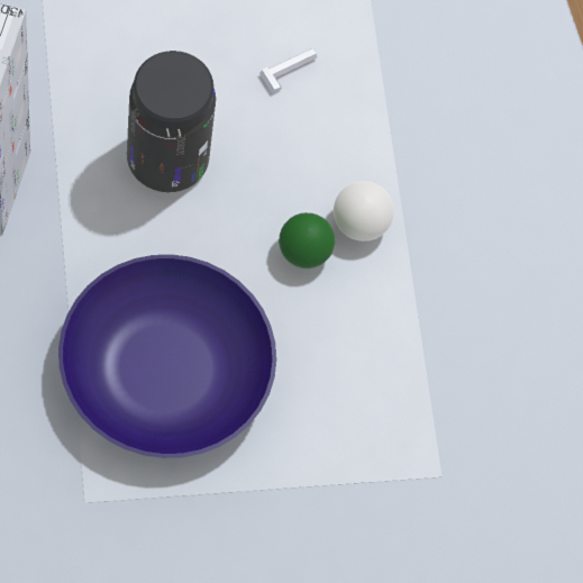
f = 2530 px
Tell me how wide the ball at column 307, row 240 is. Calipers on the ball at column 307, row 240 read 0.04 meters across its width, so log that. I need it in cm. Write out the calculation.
Real size = 4.0 cm (your figure)
So the width is 4.0 cm.
